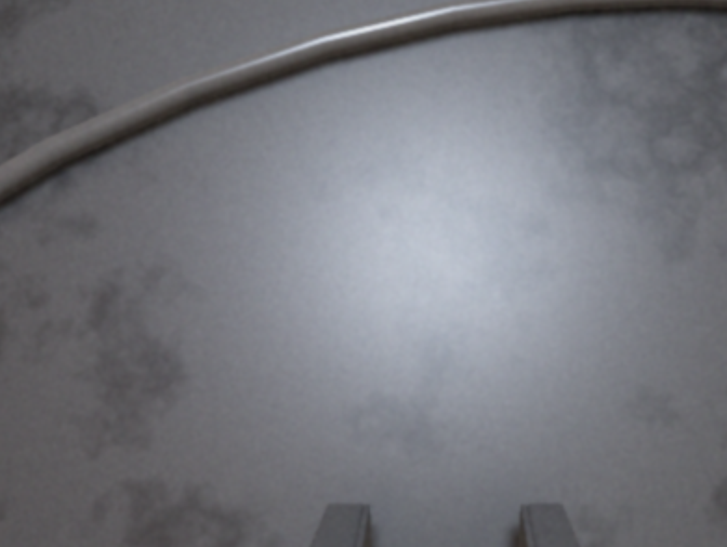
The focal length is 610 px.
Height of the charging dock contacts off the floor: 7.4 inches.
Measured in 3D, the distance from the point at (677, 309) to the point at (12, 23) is 7.4 inches.
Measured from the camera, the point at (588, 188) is 5.9 inches away.
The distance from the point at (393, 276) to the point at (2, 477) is 3.8 inches.
